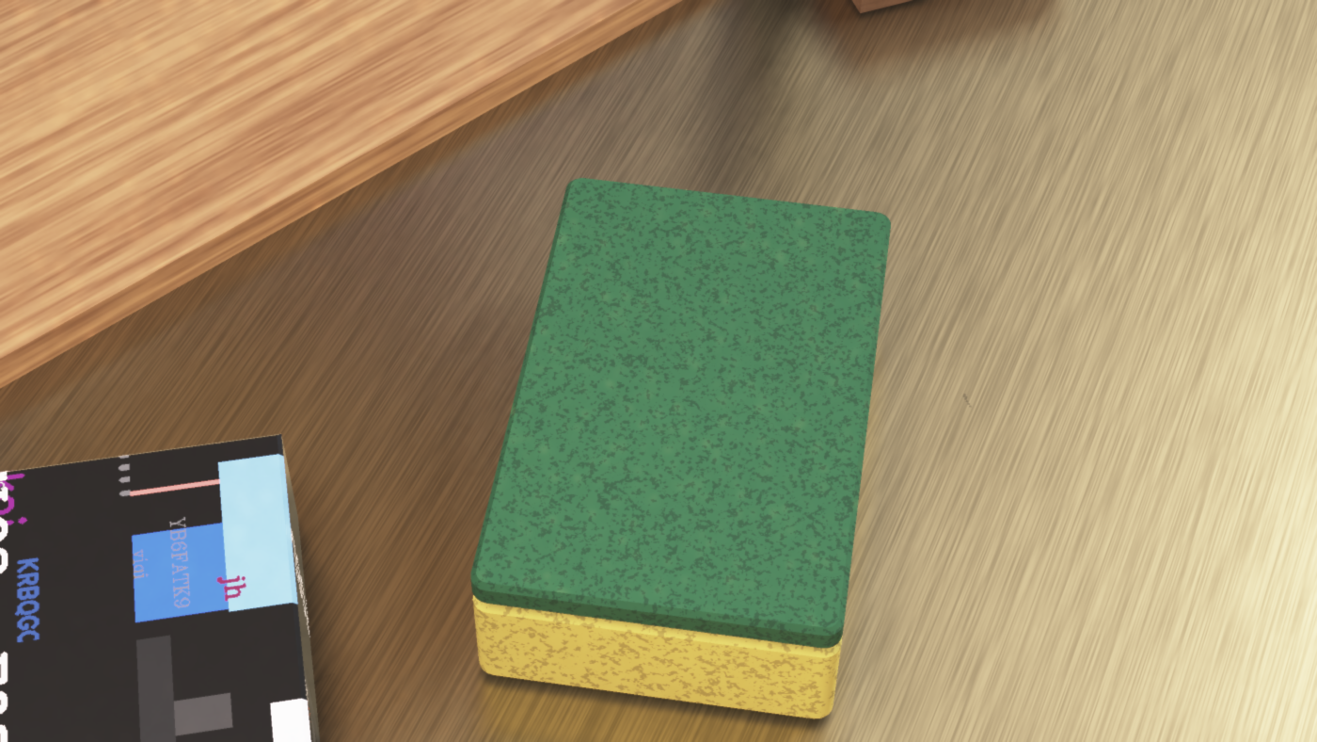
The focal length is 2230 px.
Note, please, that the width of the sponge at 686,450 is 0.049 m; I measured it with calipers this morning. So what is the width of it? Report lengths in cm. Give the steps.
Physical size ≈ 4.9 cm (your figure)
Answer: 4.9 cm
